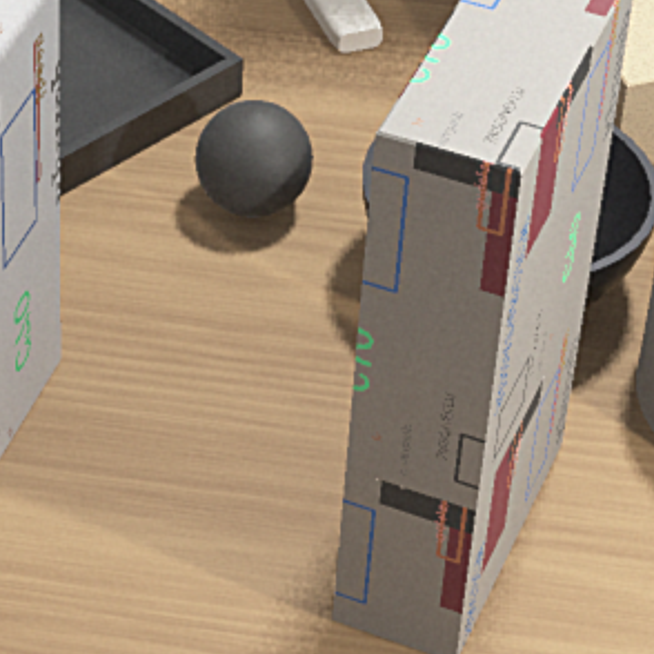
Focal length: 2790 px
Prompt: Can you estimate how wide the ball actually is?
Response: 38 mm

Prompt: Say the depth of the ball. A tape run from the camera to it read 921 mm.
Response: 921 mm

